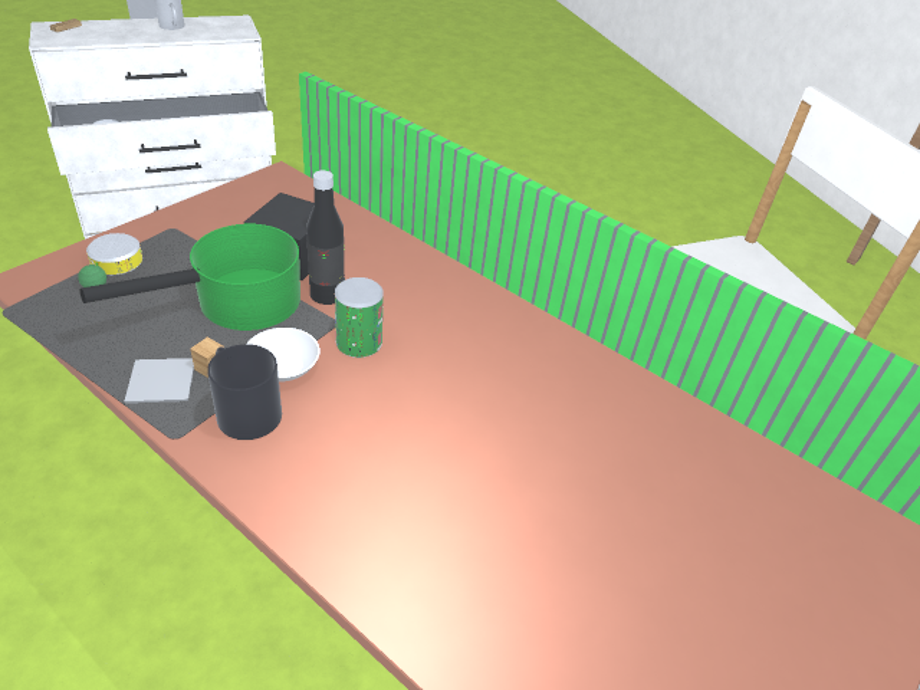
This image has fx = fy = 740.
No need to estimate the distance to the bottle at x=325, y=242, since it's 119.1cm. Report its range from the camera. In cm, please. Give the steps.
Depth ≈ 119.1 cm, as given
There's nothing to calculate: the depth is 119.1 cm.
